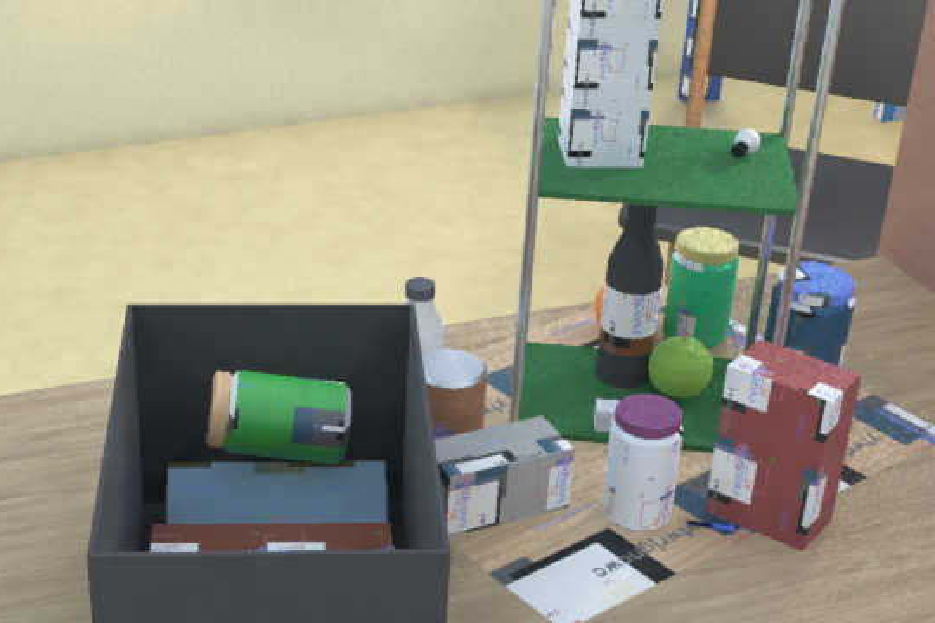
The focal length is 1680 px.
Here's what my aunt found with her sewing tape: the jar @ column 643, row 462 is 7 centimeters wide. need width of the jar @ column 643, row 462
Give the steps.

Actual size = 7.0 cm (from the question)
So the width is 7.0 cm.
